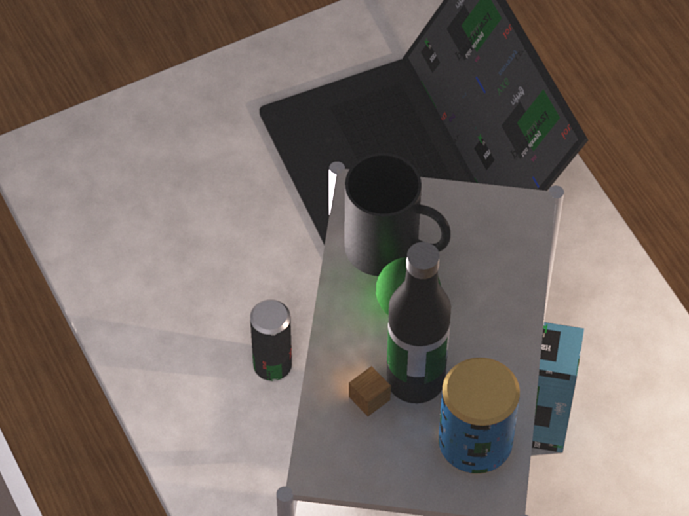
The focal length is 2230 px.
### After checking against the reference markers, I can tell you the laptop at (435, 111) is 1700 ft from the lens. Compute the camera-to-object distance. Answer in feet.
Roughly 10.6 ft. The 1700 ft figure must have the wrong number or unit.

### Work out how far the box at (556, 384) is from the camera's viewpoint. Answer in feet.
~9.2 ft

